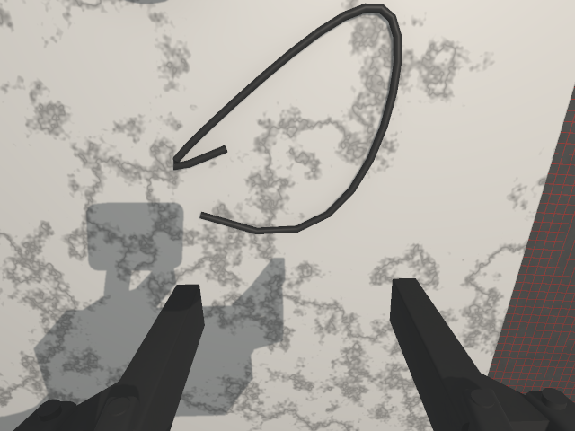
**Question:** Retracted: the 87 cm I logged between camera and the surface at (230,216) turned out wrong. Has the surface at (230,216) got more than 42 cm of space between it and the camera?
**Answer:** No.

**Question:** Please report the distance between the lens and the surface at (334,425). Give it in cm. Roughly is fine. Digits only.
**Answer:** 35

